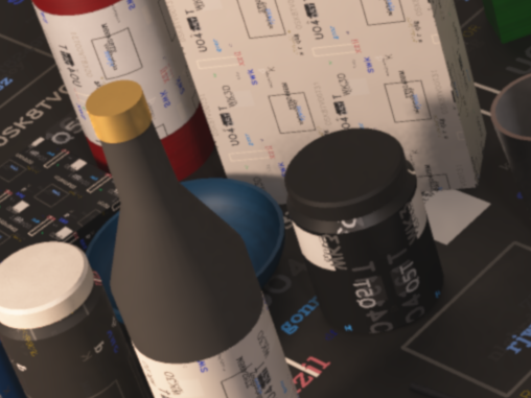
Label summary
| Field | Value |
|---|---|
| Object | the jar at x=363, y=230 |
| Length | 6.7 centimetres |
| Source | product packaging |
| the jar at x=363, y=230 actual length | 6.7 centimetres |
